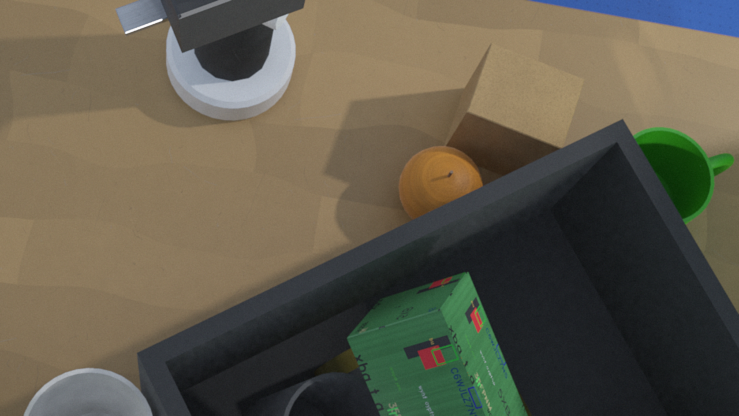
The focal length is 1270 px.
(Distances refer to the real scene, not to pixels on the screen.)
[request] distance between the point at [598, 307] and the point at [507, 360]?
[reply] Roughly 0.091 m
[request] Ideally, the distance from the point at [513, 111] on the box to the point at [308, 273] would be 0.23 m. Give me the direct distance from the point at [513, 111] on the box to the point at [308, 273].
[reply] Roughly 0.239 m
